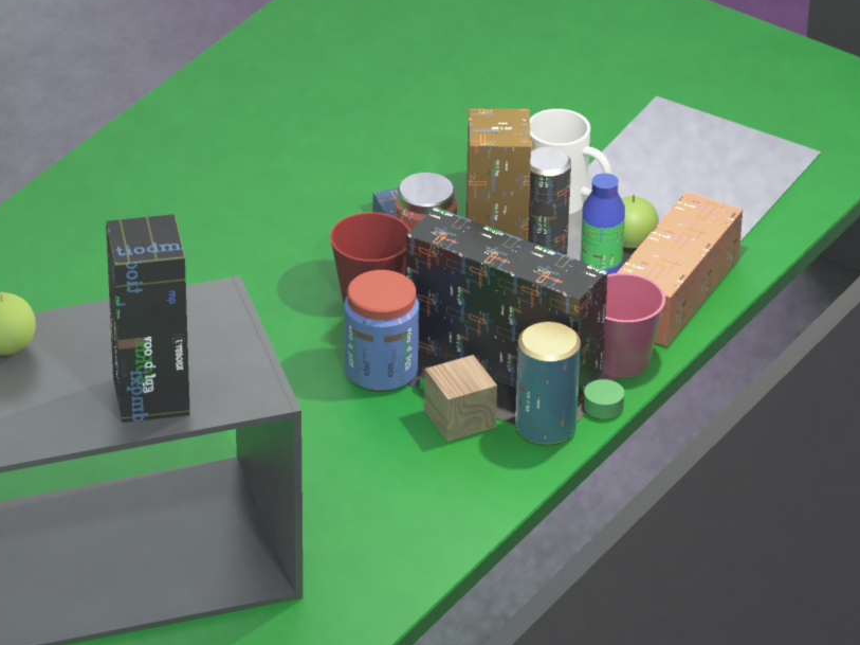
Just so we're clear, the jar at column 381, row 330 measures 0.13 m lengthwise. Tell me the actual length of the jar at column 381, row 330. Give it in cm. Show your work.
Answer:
True span: about 13.0 cm, as given
No estimate is needed, so the answer is 13.0 cm.
